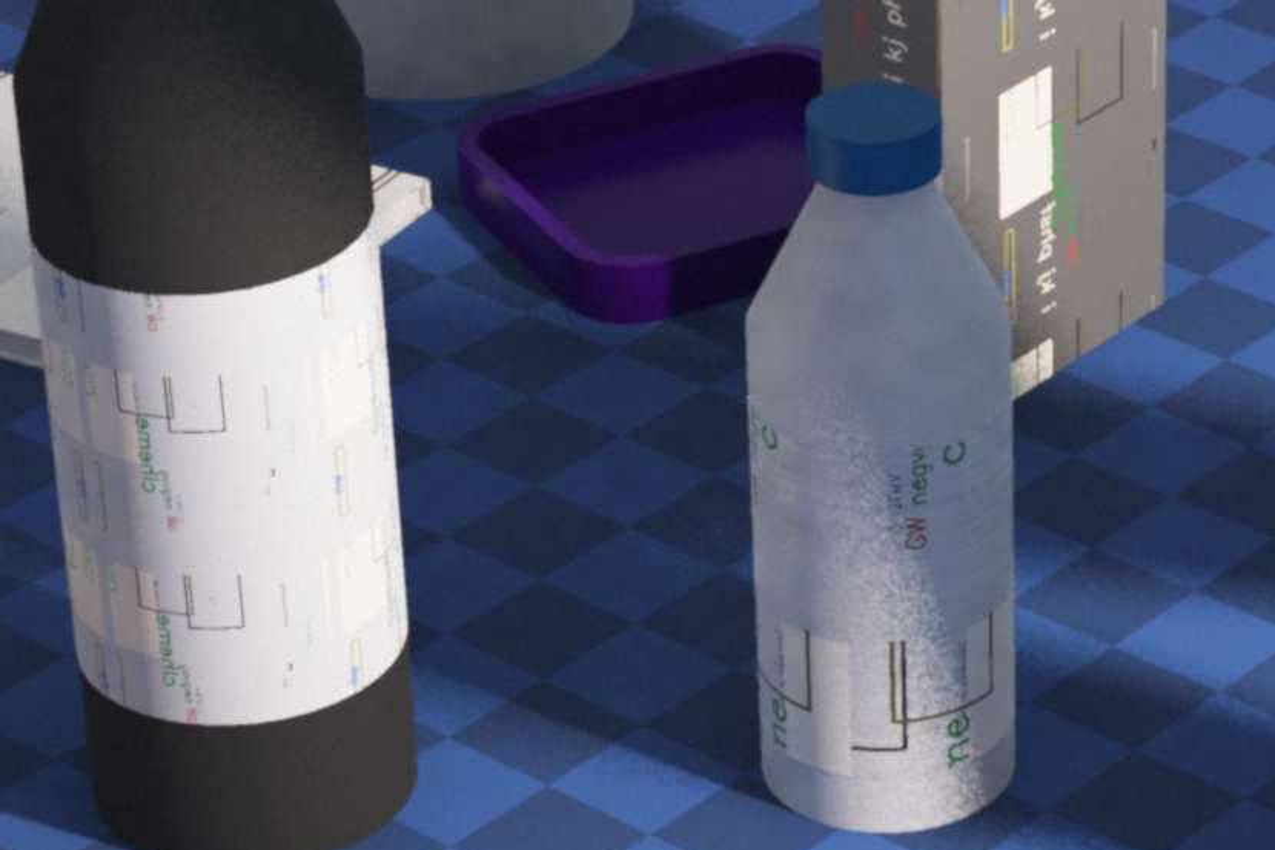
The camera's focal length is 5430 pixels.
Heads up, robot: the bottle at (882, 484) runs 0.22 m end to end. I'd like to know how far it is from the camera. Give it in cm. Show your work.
True size = 22.0 cm (given)
Edges: (872, 82), (890, 832)
Size in pixels = sqrt((890 - 872)^2 + (832 - 82)^2) = 750 px
Distance = focal length * true size / size in pixels = 5430 * 22.0 / 750 = 159.3 cm
